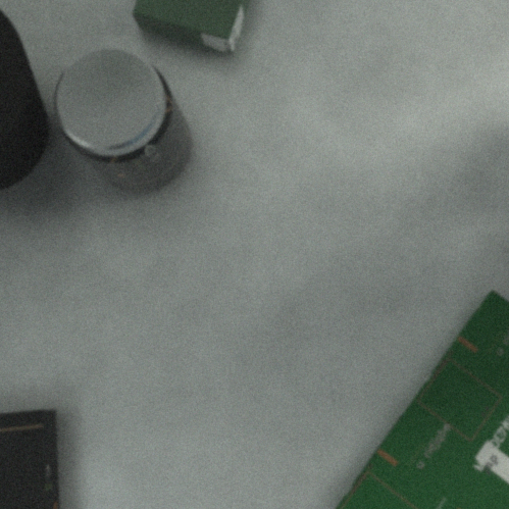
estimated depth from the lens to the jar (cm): 54.7
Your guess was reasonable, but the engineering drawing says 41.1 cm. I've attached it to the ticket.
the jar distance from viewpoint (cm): 41.1
